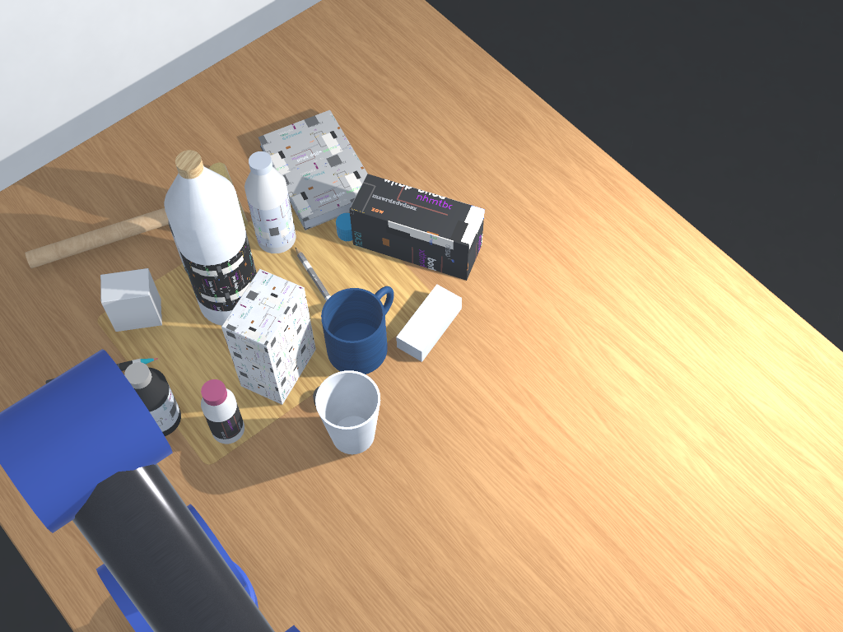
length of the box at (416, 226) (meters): 0.19
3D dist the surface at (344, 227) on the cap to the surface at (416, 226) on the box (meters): 0.13
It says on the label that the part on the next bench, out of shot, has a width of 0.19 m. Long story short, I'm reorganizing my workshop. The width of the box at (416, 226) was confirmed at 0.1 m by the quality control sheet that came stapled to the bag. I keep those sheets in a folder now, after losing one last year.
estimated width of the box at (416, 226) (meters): 0.1
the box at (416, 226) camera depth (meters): 1.44
